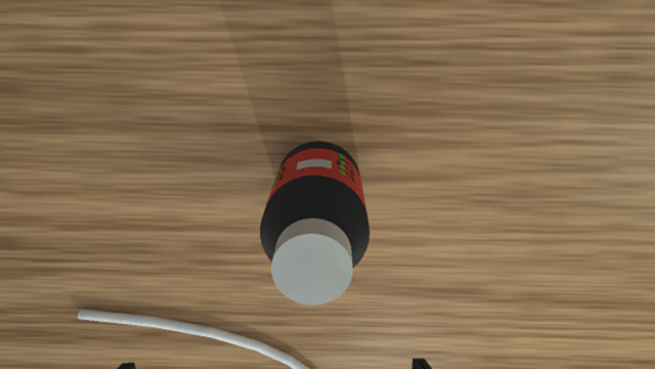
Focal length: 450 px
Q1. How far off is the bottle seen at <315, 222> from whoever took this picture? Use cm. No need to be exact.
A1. 17 centimetres

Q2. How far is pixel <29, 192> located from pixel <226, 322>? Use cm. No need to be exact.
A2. 14 centimetres

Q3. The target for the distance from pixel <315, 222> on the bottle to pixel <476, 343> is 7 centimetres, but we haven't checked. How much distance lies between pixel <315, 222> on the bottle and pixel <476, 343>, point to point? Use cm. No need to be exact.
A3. 18 centimetres

